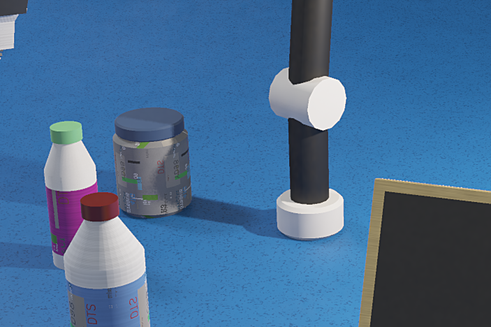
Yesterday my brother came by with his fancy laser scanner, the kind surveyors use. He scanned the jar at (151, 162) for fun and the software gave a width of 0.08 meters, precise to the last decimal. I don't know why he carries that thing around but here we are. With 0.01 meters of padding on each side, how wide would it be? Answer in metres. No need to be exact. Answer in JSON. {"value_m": 0.1}
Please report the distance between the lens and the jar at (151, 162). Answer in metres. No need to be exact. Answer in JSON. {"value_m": 1.36}
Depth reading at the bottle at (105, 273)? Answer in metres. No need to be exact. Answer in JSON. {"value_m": 1.02}
